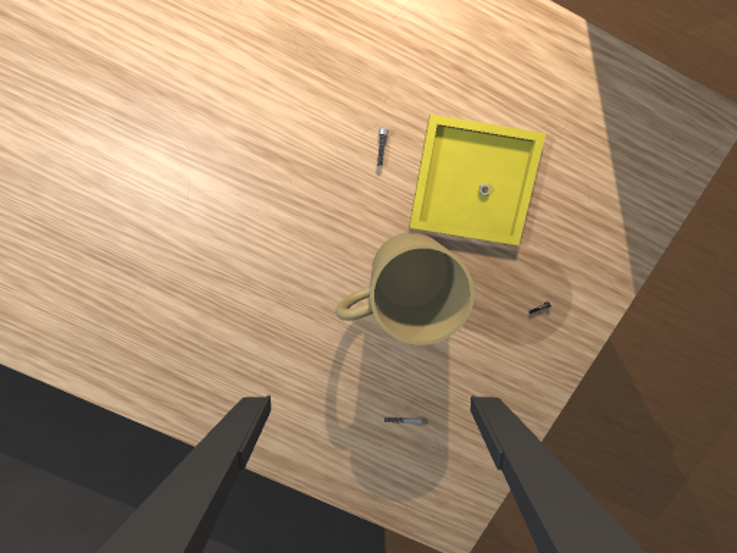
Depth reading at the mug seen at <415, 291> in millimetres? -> 399 millimeters.
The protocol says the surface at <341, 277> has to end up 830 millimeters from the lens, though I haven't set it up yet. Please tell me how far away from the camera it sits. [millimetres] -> 402 millimeters.
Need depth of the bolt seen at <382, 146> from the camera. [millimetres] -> 368 millimeters.
